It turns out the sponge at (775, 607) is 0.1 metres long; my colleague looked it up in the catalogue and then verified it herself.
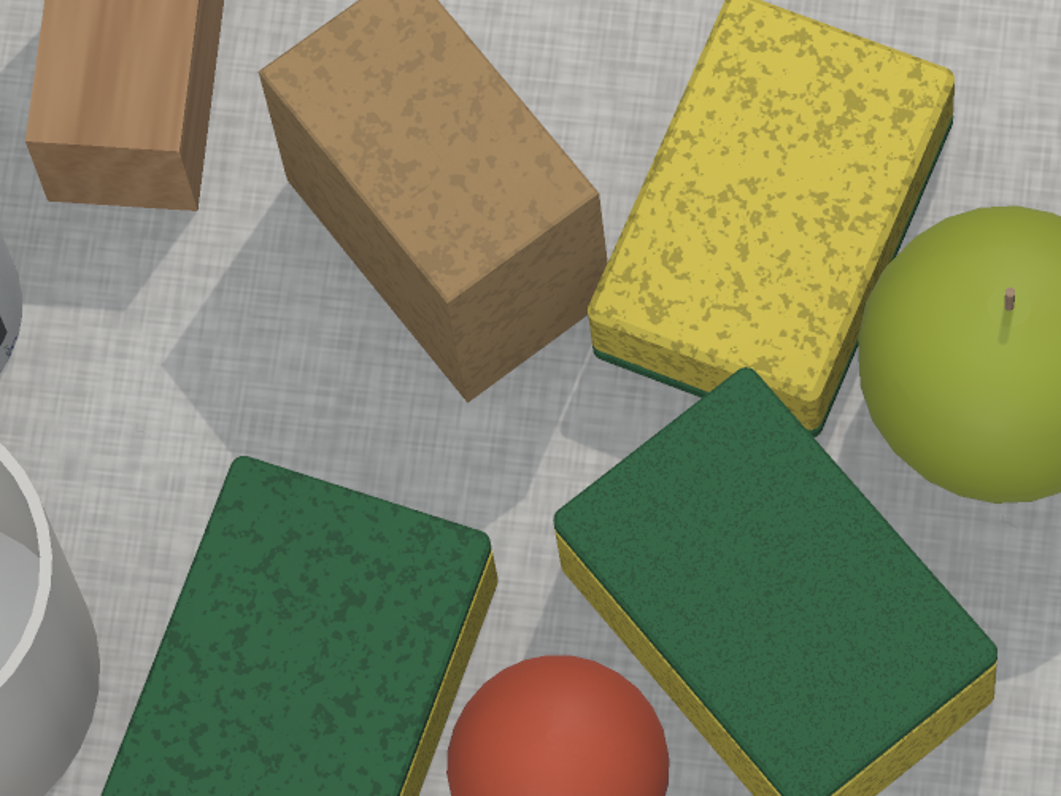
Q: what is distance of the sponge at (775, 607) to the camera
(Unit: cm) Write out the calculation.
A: Real span ≈ 10.0 cm, as given
Opposite edges: (641, 445), (912, 765)
Span in the image = sqrt((912 - 641)^2 + (765 - 445)^2) = 419 px
Focal length ≈ 5480 px
Distance from the camera = focal length * real span / span in the image = 5480 * 10.0 / 419 = 130.8 cm
